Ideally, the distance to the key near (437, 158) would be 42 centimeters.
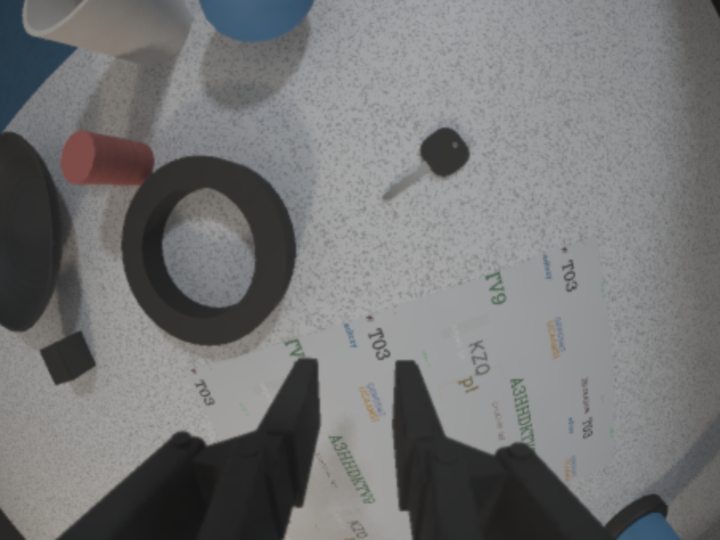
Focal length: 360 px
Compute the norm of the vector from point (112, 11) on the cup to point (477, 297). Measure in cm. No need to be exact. 26
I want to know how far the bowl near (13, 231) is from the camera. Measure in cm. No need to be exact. 22
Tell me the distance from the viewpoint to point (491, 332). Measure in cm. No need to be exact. 21
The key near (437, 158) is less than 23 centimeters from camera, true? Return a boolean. true
